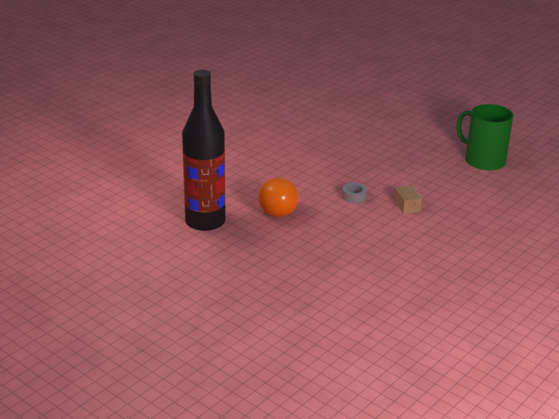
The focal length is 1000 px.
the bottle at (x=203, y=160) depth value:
178 cm.
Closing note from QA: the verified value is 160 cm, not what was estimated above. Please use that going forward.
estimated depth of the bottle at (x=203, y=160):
160 cm.
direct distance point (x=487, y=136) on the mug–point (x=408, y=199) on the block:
23 cm.
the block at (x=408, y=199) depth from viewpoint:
172 cm.
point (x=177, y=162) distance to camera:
187 cm.
